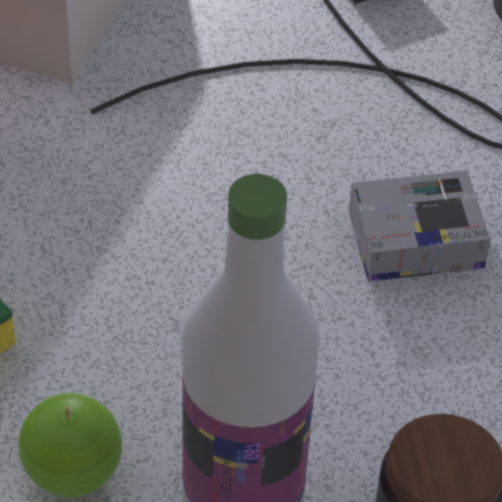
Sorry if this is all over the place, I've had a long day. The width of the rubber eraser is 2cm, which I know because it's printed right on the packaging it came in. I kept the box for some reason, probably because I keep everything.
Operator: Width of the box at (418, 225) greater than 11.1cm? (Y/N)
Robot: N
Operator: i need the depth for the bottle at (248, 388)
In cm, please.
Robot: 97cm
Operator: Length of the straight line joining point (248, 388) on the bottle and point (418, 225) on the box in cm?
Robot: 32cm
